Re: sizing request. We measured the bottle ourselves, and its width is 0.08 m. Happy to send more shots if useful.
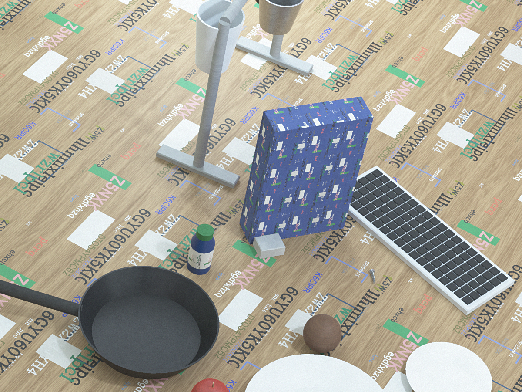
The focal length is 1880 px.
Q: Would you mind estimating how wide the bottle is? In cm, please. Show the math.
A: Physical size ≈ 8.0 cm (as stated)
So the width is 8.0 cm.
